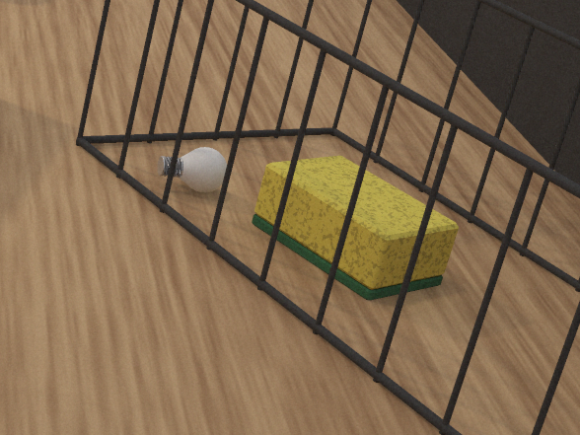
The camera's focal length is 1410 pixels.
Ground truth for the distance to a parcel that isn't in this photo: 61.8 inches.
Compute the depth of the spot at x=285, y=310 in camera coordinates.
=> approximately 28 inches
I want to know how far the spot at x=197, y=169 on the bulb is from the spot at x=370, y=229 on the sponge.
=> approximately 4.9 inches
